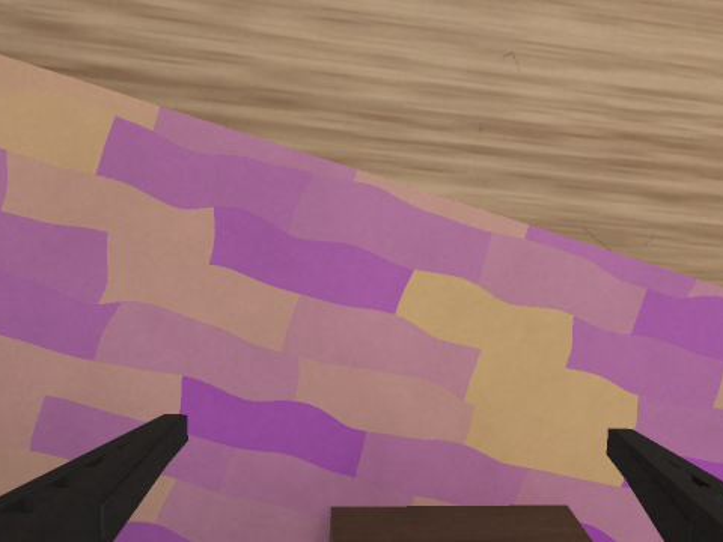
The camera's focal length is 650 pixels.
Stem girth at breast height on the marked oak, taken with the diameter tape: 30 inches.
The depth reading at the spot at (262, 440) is 8.3 inches.
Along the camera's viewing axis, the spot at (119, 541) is 8.4 inches out.
